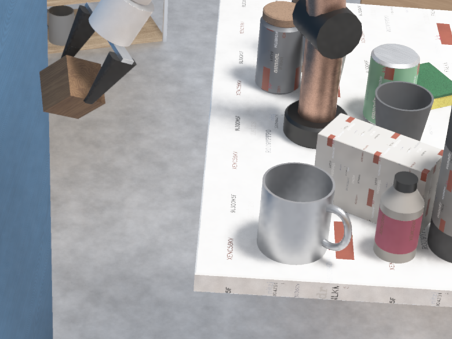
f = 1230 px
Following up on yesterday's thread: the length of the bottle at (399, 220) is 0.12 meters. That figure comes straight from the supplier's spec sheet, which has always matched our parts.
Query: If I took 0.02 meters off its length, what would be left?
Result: 0.1 meters
